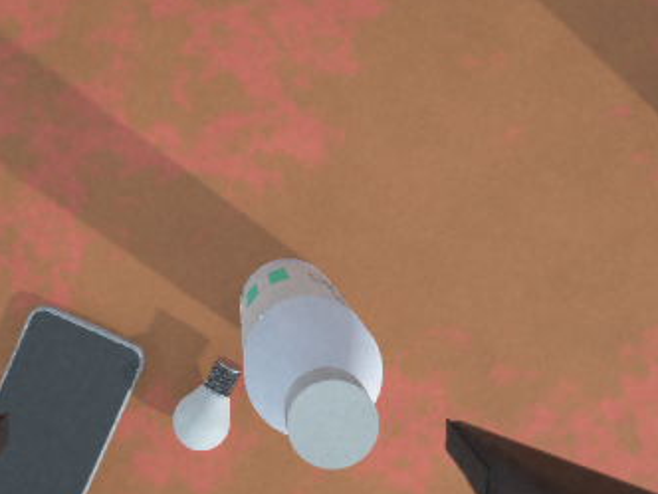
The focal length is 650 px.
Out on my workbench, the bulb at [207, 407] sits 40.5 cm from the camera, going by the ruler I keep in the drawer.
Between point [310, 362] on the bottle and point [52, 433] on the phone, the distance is 23.8 cm.
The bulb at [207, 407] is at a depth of 40.5 cm.
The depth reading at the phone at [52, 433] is 41.4 cm.
